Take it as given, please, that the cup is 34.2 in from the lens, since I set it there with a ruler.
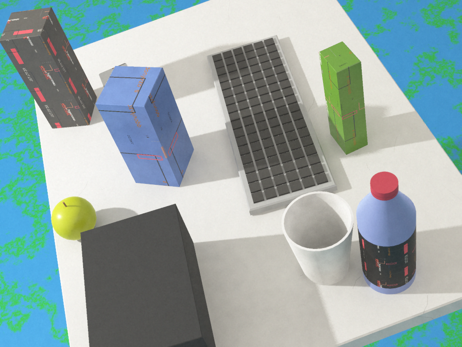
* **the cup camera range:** 34.2 in.
